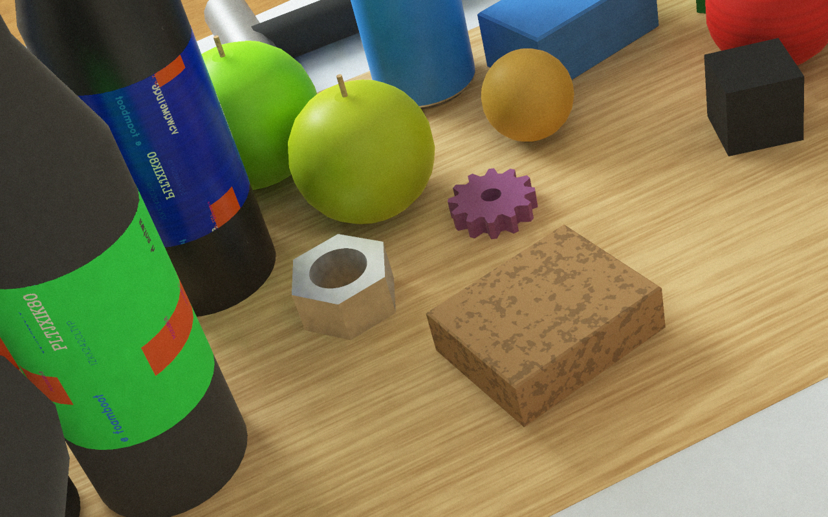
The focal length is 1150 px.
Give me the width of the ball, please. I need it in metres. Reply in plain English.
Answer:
Edge to edge, the ball spans 0.042 m.
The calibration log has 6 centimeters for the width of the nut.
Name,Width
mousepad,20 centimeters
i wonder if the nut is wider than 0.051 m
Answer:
yes
